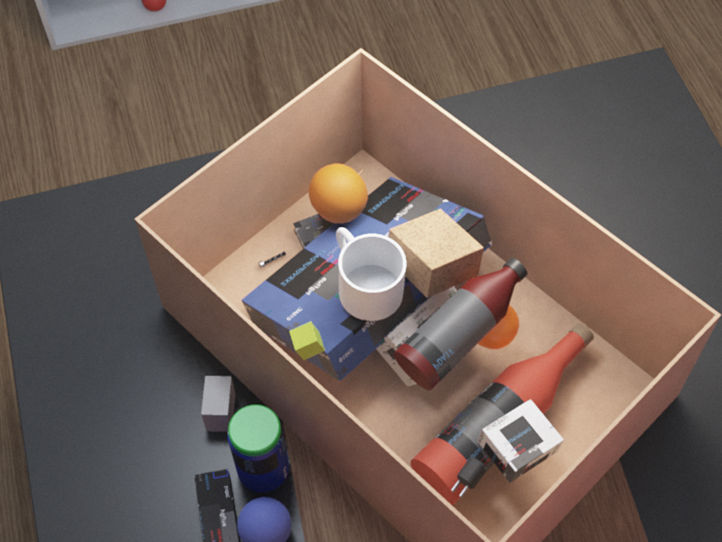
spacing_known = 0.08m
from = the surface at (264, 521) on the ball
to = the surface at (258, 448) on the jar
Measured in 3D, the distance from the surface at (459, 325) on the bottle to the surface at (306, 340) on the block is 0.16m.
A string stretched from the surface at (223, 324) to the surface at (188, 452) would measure 0.16m.
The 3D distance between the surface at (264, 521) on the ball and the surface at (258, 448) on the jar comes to 0.08m.
